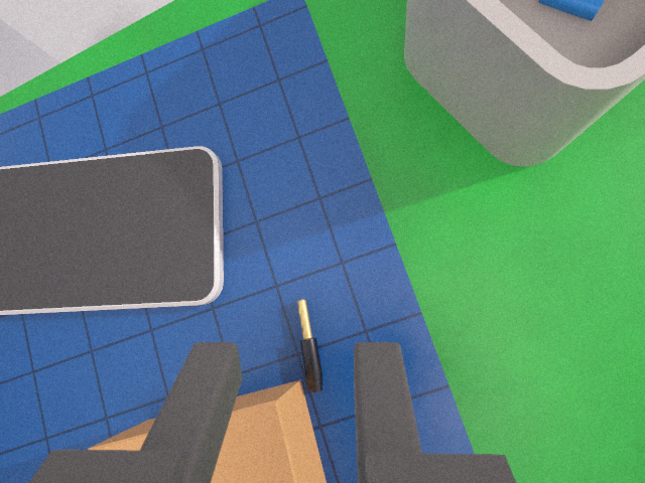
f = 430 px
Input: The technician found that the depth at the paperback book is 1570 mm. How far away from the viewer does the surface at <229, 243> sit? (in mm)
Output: 211
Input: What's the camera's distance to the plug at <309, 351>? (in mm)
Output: 190
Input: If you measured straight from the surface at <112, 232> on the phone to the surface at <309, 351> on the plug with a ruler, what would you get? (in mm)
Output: 113
